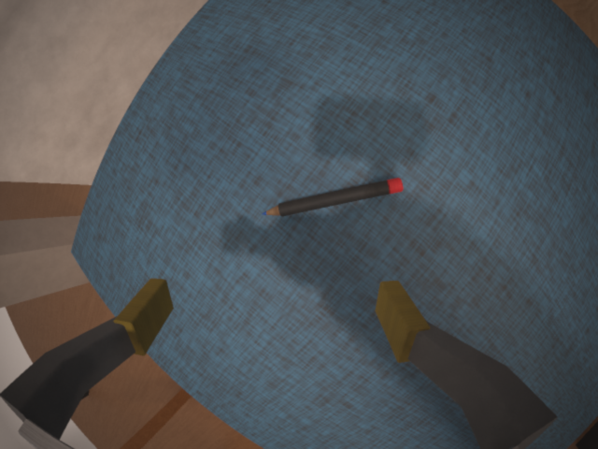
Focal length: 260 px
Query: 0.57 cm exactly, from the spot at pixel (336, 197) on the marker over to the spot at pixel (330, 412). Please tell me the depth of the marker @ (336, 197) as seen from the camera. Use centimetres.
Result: 20.7 cm
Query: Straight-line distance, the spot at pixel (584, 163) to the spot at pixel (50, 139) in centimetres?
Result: 84 cm
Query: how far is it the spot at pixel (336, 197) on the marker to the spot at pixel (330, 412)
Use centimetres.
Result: Roughly 23 cm. The 0.57 cm figure must have the wrong number or unit.
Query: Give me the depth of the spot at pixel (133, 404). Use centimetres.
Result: 142.8 cm
